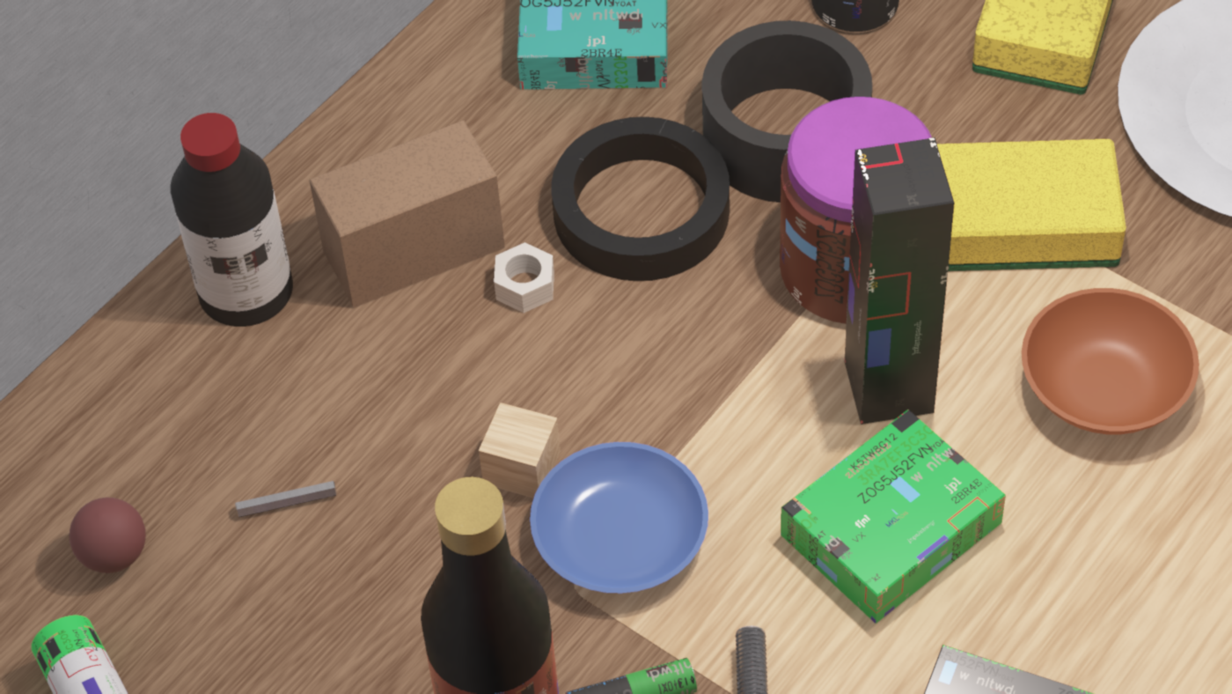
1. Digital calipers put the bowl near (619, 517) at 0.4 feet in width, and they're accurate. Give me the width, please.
0.4 feet
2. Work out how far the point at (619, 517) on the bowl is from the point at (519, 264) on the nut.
0.8 feet
